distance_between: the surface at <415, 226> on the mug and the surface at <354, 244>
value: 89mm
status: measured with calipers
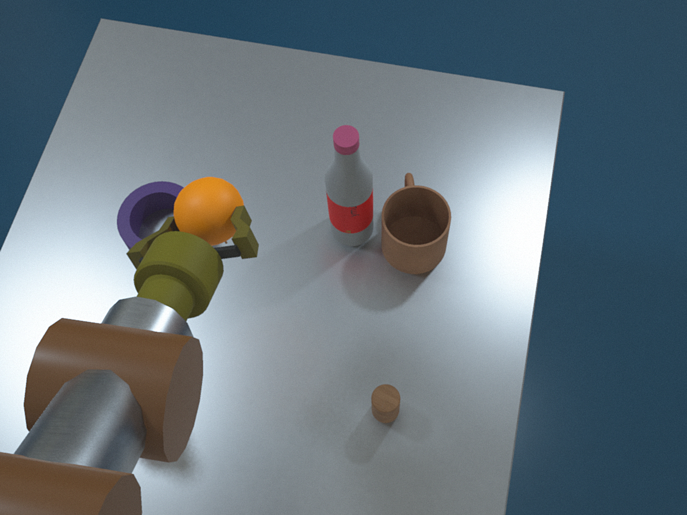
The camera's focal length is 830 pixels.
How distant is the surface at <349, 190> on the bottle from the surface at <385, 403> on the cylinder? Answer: About 262mm
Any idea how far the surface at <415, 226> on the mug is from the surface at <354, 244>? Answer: 89mm
